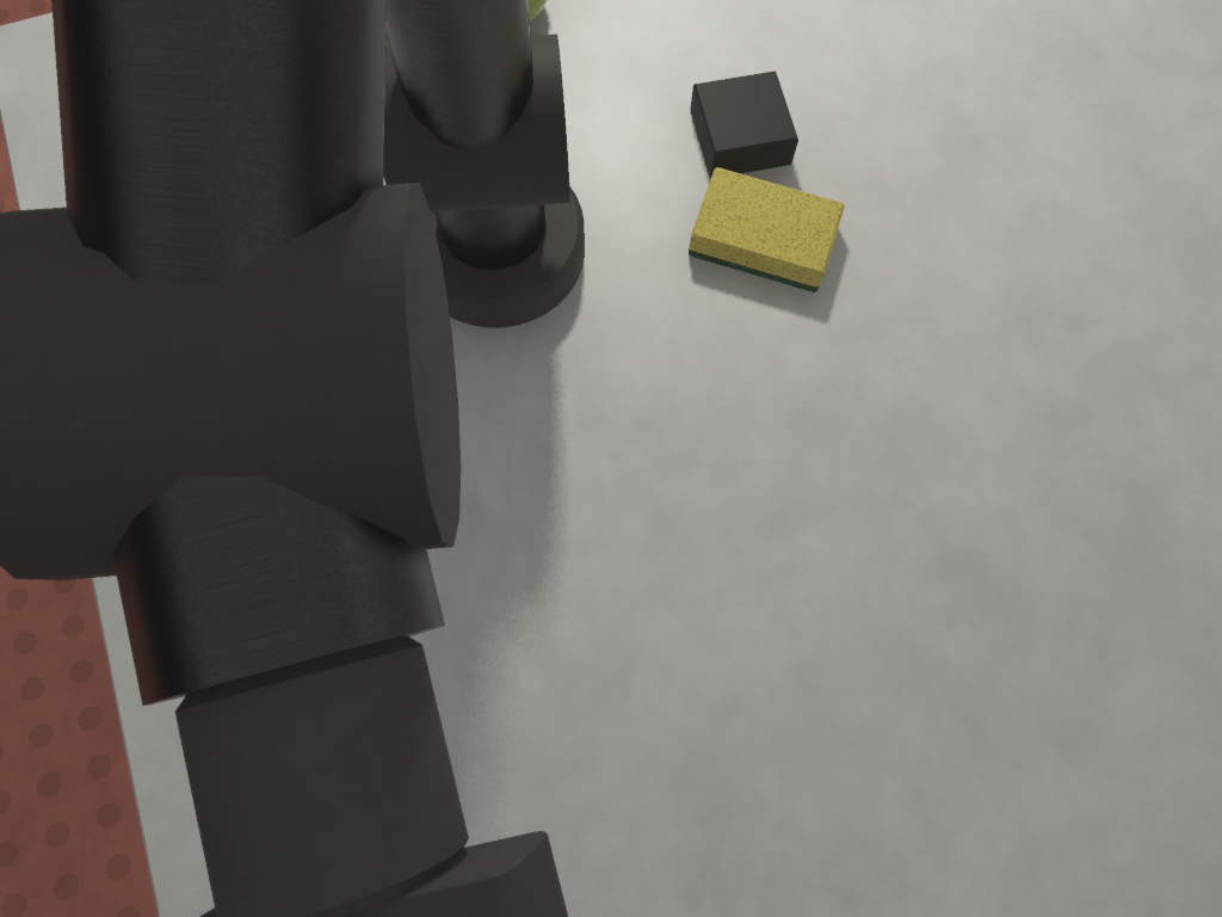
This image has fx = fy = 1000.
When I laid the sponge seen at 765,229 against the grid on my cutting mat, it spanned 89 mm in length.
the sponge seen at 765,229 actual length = 89 mm
